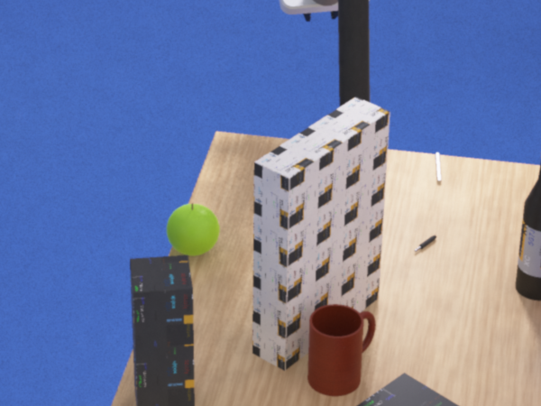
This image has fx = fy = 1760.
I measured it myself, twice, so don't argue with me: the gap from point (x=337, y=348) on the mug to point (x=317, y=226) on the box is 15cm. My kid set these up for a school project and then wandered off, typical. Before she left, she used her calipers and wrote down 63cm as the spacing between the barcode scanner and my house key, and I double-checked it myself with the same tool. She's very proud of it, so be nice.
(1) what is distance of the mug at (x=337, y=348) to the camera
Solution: That's 214cm.
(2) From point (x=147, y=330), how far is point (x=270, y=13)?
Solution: Straight line: 289cm.
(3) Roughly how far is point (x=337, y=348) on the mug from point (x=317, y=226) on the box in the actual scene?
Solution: I'll go with the given 15cm.
